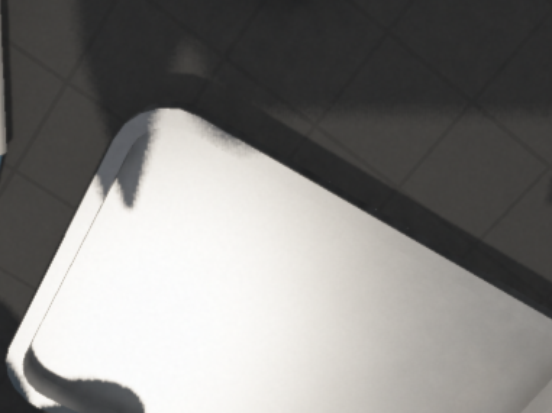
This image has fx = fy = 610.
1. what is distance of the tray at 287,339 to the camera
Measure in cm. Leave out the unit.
19.5
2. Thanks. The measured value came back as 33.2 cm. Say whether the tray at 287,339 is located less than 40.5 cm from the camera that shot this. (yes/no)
Yes.
